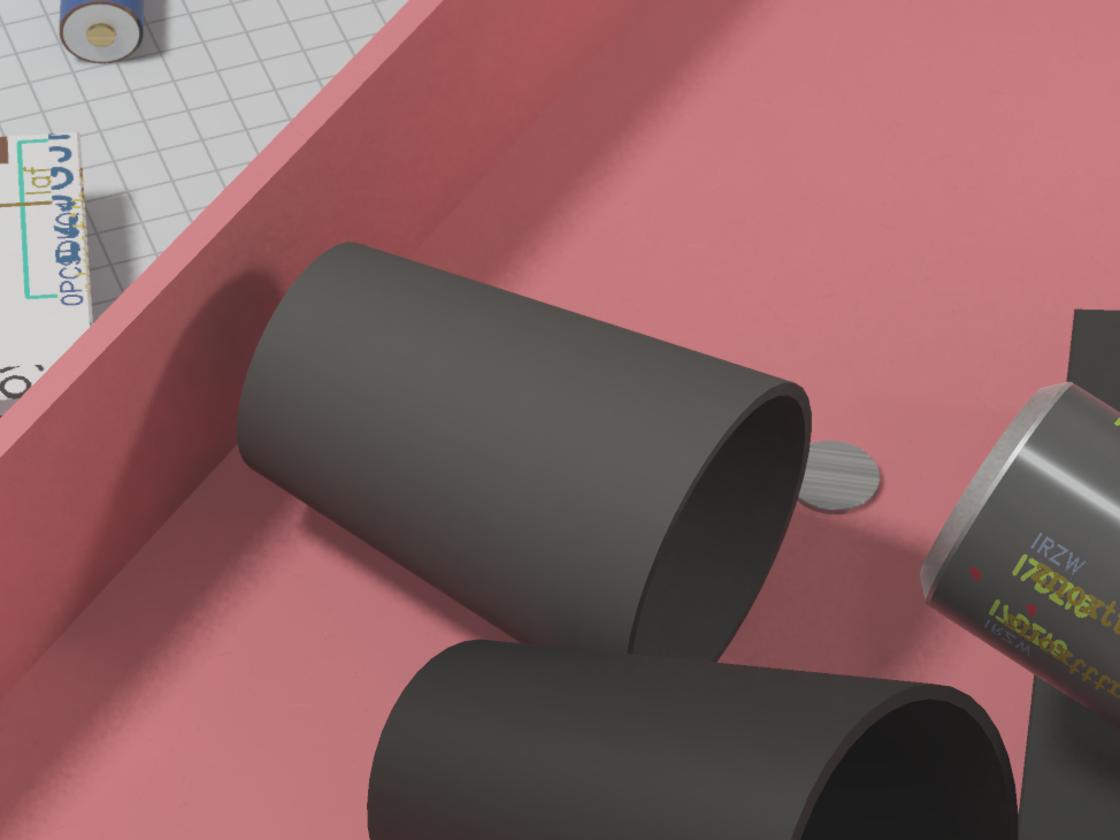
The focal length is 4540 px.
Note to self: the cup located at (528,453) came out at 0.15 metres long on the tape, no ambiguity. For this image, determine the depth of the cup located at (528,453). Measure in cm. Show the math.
True size: about 15.0 cm (from the question)
Endpoints: (245, 380), (778, 551)
Size in pixels = sqrt((778 - 245)^2 + (551 - 380)^2) = 560 px
Distance from the camera = focal length * true size / size in pixels = 4540 * 15.0 / 560 = 121.6 cm
